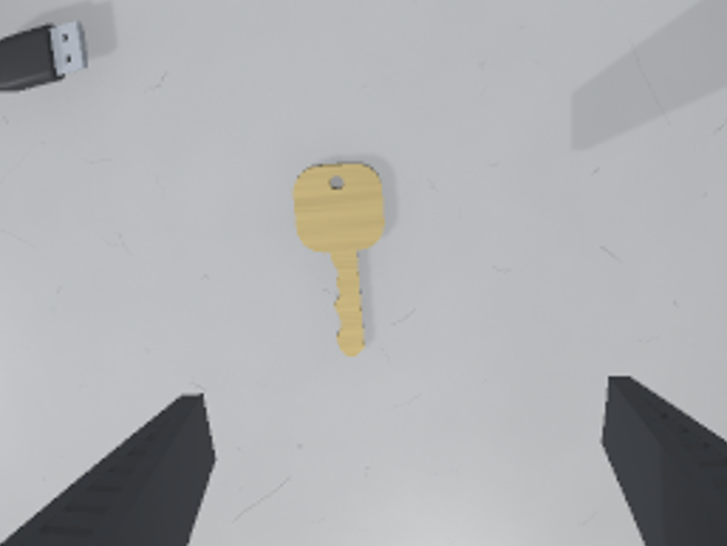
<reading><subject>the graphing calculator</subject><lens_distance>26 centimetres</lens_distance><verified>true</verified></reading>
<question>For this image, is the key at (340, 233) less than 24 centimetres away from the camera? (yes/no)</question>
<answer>Yes.</answer>
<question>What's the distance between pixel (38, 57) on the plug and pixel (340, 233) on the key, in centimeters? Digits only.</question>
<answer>10</answer>
